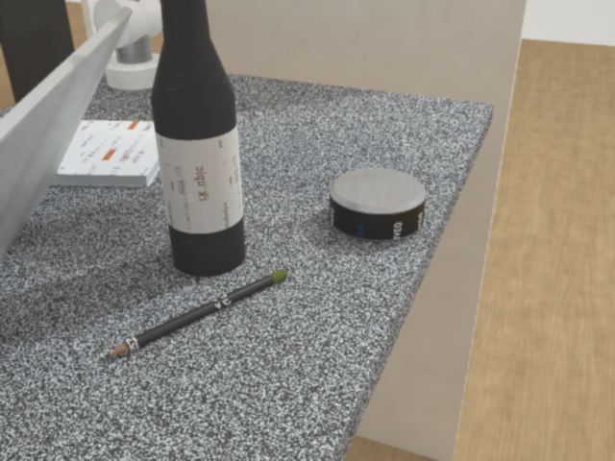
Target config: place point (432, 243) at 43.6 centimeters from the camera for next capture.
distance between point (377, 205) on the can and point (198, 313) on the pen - 17.5 centimeters
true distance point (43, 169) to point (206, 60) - 17.5 centimeters
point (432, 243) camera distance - 55.4 centimeters
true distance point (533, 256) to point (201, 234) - 183.5 centimeters
